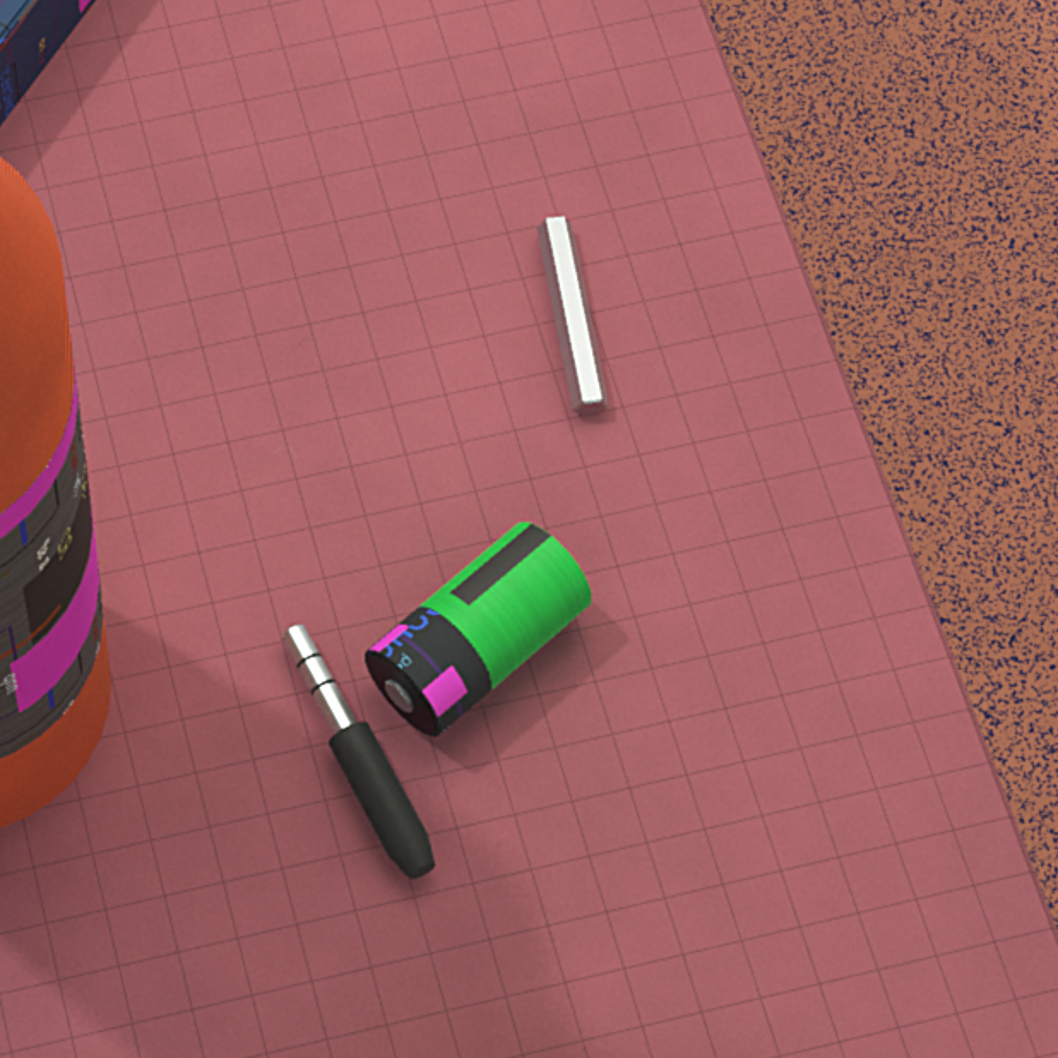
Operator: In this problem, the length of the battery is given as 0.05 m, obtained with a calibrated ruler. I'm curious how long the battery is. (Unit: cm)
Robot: 5 cm
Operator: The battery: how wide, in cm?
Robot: 2.3 cm
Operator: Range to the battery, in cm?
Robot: 64 cm
